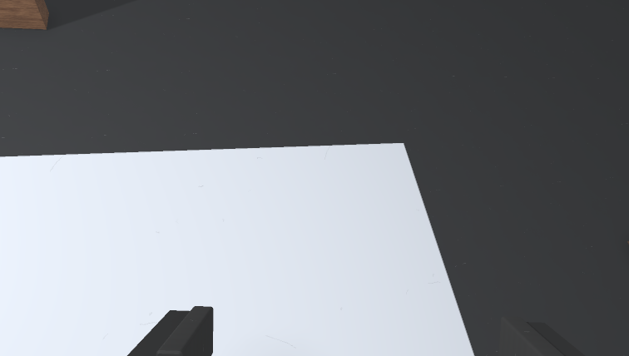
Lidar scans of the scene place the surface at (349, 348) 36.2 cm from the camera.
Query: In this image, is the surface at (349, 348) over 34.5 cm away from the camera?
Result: Yes.
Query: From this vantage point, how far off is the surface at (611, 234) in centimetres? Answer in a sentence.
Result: Relative to the camera, the surface at (611, 234) sits at a depth of 142.8 cm.
